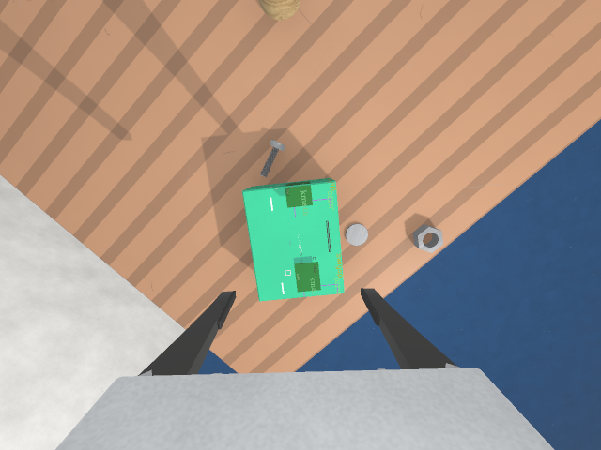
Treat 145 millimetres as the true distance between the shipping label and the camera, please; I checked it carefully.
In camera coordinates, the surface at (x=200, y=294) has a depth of 239 millimetres.
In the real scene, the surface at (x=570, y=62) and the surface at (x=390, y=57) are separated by 130 millimetres, point to point.
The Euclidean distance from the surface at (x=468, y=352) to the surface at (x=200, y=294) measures 1472 millimetres.
